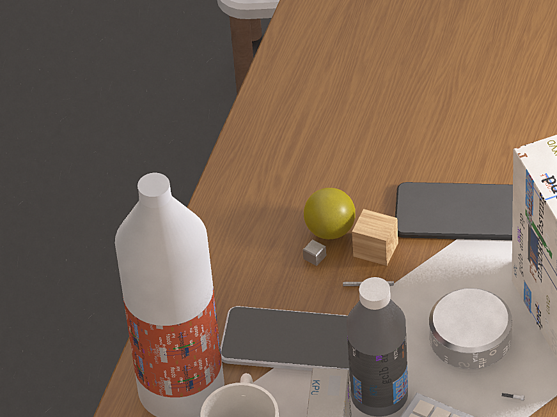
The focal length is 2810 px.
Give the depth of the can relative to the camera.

9.4 ft

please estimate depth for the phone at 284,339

9.5 ft

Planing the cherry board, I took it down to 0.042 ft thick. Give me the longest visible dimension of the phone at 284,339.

0.4 ft

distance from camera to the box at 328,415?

9 ft

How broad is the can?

0.3 ft

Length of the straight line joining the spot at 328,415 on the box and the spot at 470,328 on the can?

0.7 ft

